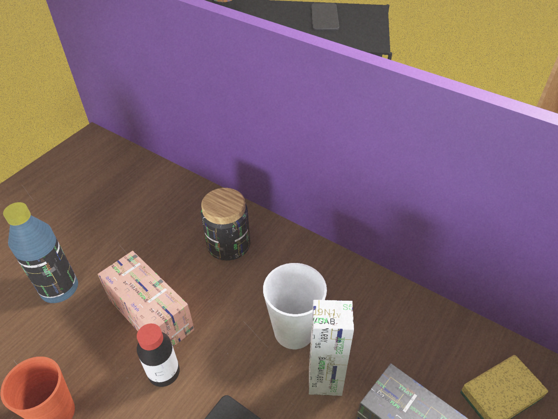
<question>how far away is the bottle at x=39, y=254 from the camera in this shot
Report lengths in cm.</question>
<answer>The depth is 71 cm.</answer>
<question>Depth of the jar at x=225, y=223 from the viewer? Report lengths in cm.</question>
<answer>The jar at x=225, y=223 sits about 77.2 cm away.</answer>
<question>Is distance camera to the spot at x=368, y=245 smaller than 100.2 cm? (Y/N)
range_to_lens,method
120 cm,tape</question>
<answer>N.</answer>
